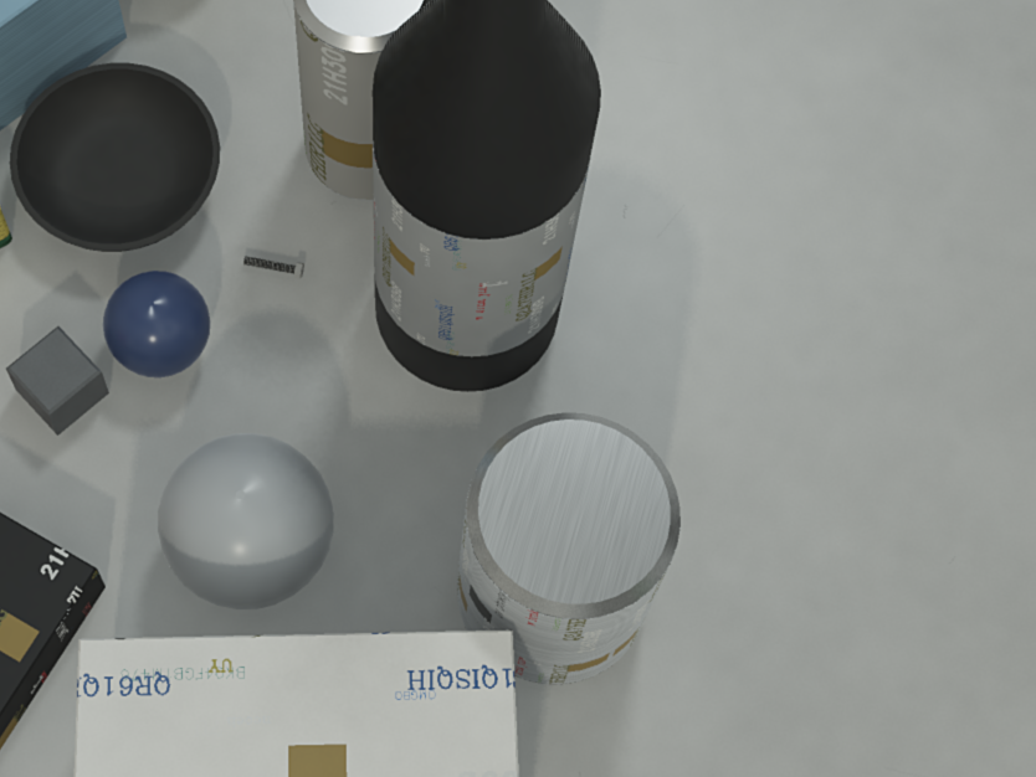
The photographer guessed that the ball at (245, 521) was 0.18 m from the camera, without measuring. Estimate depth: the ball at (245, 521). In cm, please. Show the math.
Actual span ≈ 6.5 cm
Edges: (158, 521), (332, 521)
Span in the image = 332 - 158 = 174 px
Focal length ≈ 2120 px
Distance from the camera = focal length * actual span / span in the image = 2120 * 6.5 / 174 = 79.2 cm
